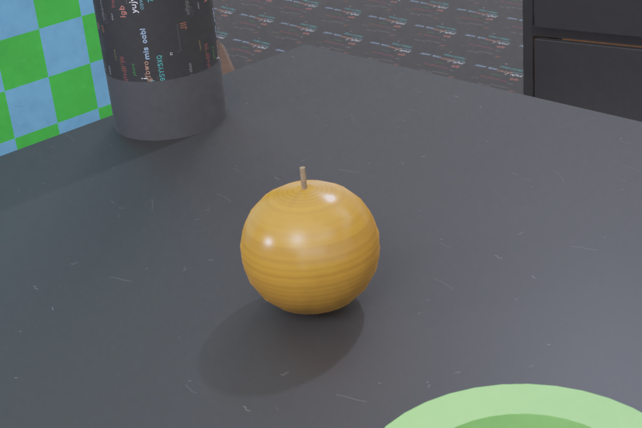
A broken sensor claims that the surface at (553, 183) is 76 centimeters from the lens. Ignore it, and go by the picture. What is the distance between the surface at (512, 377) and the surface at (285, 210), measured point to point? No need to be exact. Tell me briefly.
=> That's roughly 12 centimeters.
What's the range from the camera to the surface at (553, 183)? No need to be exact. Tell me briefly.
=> That's 63 centimeters.
